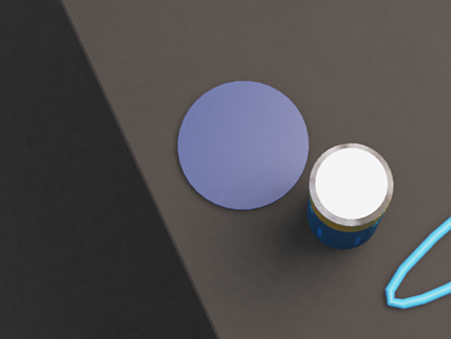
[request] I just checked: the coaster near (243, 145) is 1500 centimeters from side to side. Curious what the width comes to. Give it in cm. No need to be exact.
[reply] It looks closer to 10 centimeters, so I'd double-check that 1500 centimeters.
